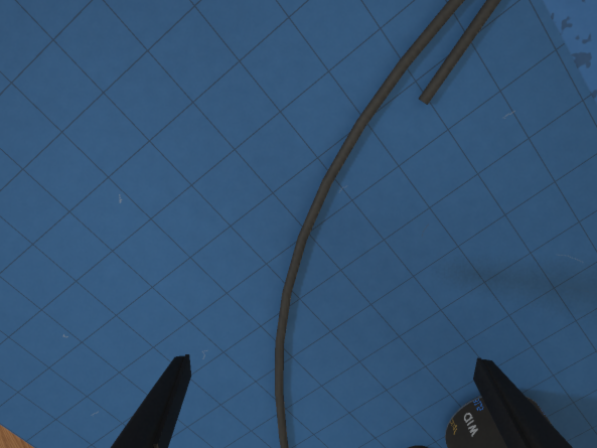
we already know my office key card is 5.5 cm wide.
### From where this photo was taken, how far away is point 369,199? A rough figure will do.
Around 20 cm.

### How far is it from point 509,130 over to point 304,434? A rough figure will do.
They're about 18 cm apart.

